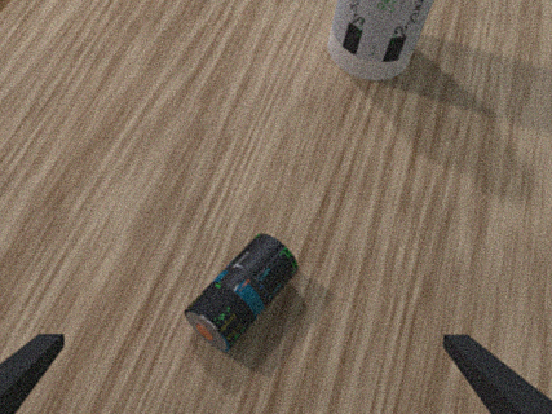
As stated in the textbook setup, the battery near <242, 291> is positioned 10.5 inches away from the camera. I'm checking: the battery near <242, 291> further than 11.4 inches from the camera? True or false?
false
